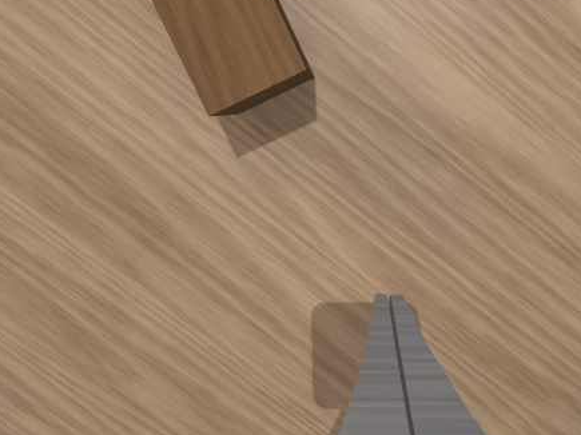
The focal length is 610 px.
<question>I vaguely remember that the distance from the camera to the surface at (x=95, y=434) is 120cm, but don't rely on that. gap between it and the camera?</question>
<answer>31.9cm.</answer>
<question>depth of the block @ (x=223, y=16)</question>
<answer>21.7cm.</answer>
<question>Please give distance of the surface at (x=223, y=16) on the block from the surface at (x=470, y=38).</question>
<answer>11.7cm.</answer>
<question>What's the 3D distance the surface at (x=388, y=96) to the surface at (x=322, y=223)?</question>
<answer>6.7cm.</answer>
